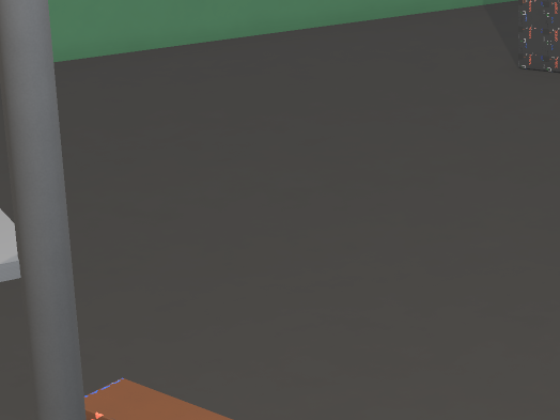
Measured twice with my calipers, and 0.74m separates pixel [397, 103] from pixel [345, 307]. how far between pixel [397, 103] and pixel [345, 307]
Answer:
0.74m
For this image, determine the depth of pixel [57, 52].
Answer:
~3.2m
